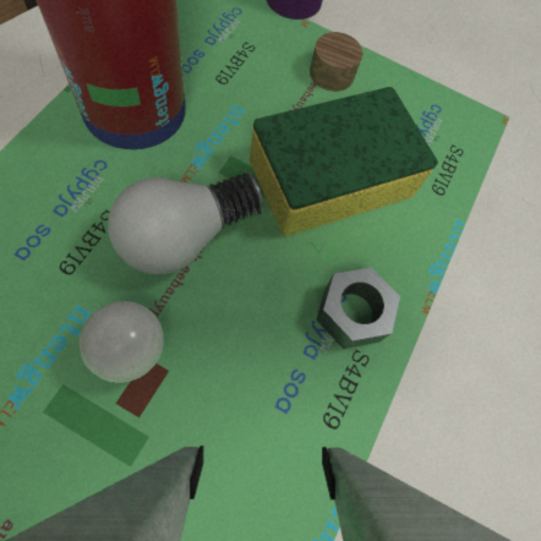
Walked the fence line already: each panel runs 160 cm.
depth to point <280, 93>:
33 cm
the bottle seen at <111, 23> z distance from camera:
21 cm
